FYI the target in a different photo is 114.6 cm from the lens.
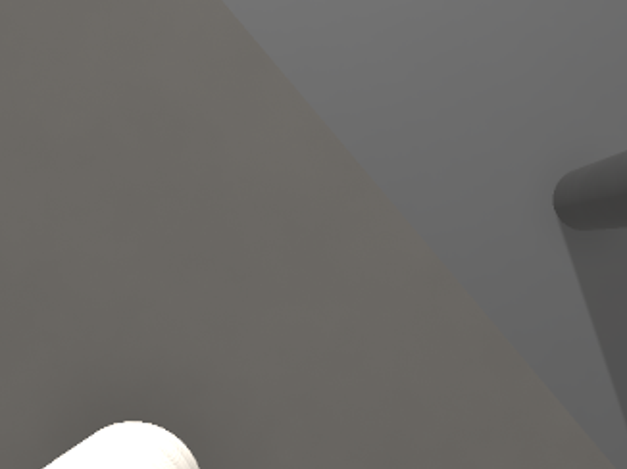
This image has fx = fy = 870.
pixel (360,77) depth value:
126.7 cm
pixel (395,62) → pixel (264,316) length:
96.6 cm
